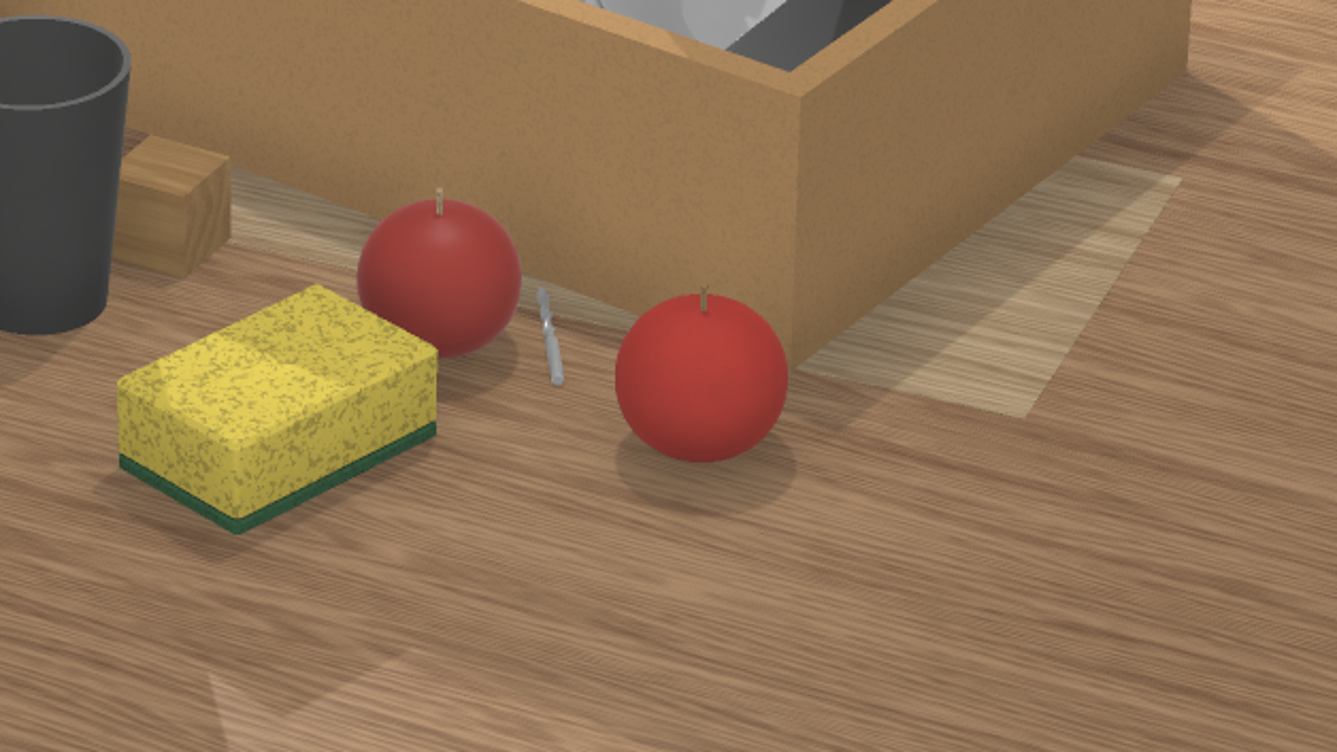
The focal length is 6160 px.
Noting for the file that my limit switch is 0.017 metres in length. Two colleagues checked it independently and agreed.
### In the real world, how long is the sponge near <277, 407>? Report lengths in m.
0.12 metres

